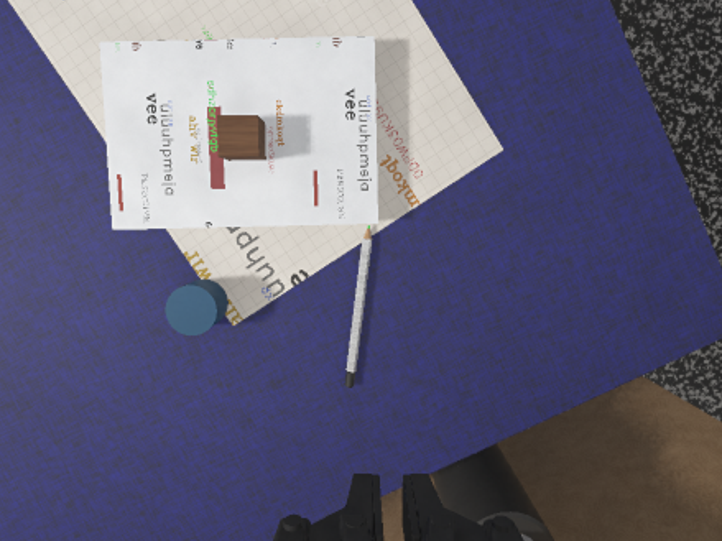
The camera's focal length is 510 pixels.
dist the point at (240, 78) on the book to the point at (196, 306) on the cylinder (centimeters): 18.7
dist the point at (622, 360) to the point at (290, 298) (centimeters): 30.3
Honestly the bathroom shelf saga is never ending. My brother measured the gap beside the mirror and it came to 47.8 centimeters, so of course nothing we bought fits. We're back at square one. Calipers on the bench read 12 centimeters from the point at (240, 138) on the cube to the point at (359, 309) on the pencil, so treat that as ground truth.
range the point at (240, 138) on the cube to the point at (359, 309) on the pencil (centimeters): 12
